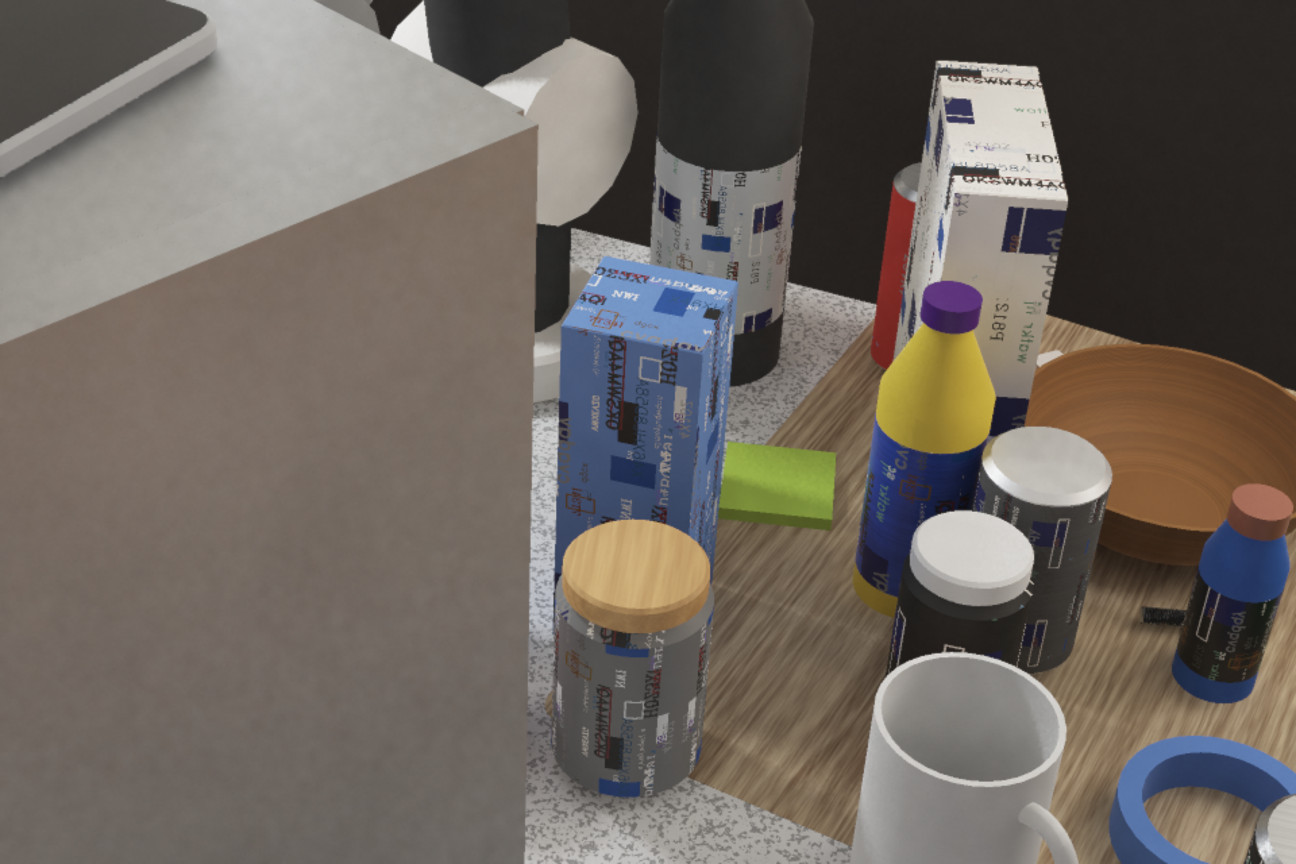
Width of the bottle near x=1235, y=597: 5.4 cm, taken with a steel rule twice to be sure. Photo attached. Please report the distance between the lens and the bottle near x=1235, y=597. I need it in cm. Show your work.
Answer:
Real size ≈ 5.4 cm (your figure)
Edge pixels: (1195, 581), (1278, 605)
Size in pixels = √((1278 - 1195)² + (605 - 581)²) = 86 px
Focal length ≈ 2020 px
Depth = focal length · real size / size in pixels = 2020 · 5.4 / 86 = 126.8 cm
